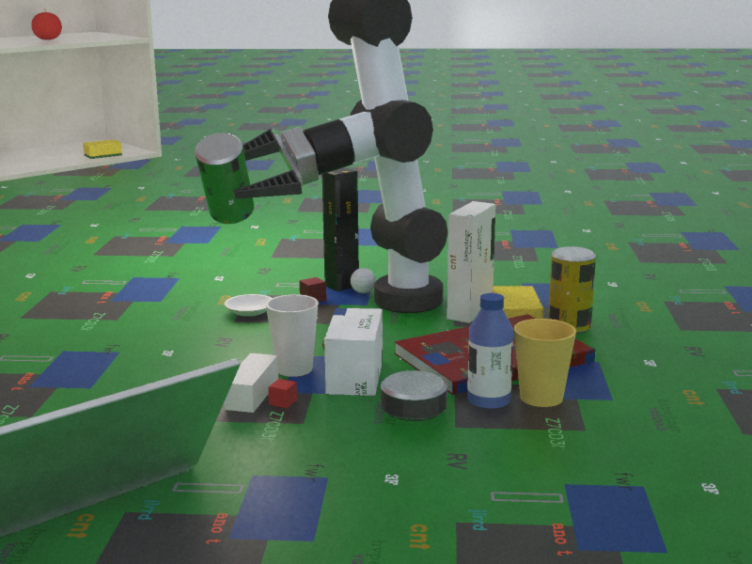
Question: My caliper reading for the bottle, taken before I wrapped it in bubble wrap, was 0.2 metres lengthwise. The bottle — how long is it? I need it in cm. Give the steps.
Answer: True size = 20.0 cm, as given
No estimate is needed, so the answer is 20.0 cm.
